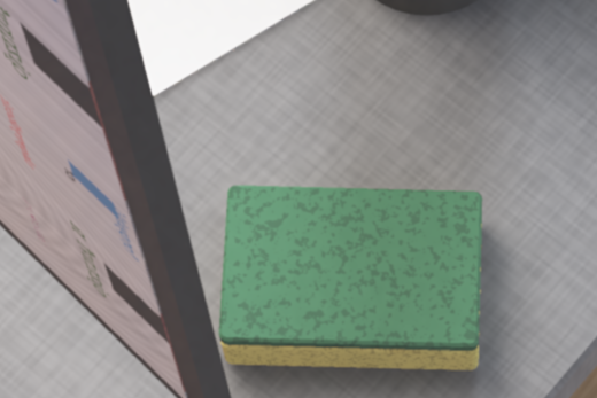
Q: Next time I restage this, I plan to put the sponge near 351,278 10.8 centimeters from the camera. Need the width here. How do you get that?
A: Distance ≈ 87.7 cm
Opposite edges: (348, 365), (352, 188)
Apparent span = sqrt((352 - 348)^2 + (365 - 188)^2) = 177 px
Focal length ≈ 2630 px
Actual span = distance * apparent span / focal length = 87.7 * 177 / 2630 = 5.9 cm
